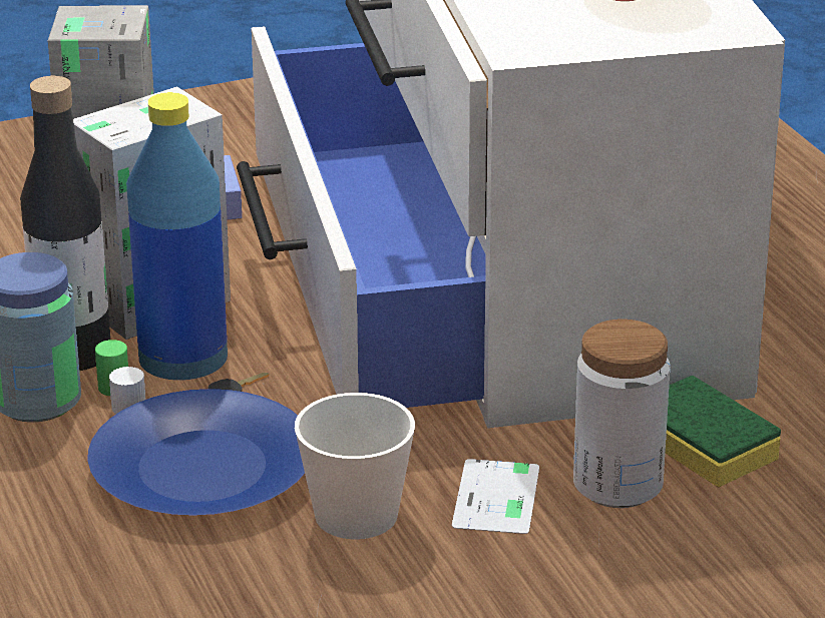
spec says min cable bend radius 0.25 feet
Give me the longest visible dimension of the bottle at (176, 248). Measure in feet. roughly 0.7 feet
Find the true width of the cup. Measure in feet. roughly 0.2 feet
